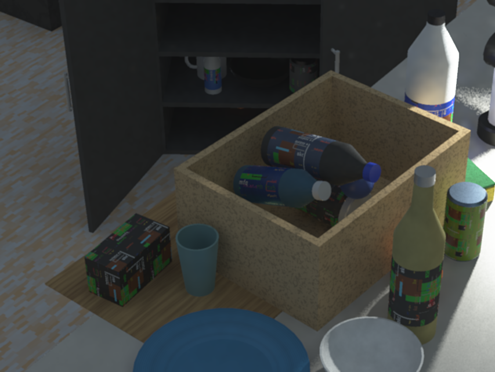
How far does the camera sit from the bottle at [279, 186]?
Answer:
roughly 1.84 m
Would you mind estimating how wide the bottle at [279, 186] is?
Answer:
roughly 0.06 m
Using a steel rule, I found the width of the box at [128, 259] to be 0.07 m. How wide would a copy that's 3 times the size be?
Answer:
0.21 m
